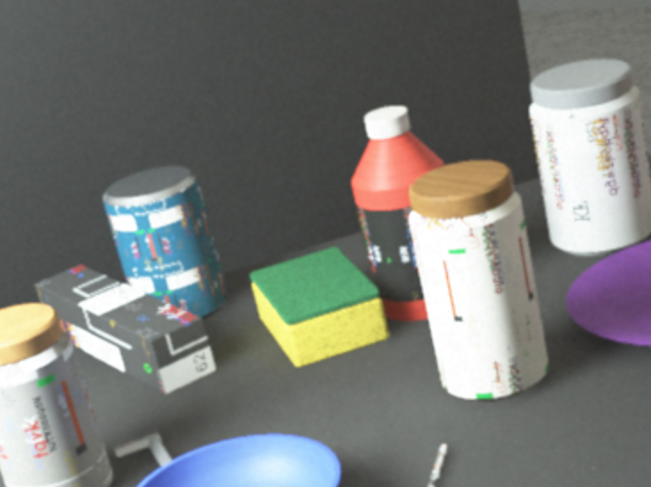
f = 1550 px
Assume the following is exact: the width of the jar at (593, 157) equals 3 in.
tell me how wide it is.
3 in
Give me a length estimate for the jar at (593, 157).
5 in
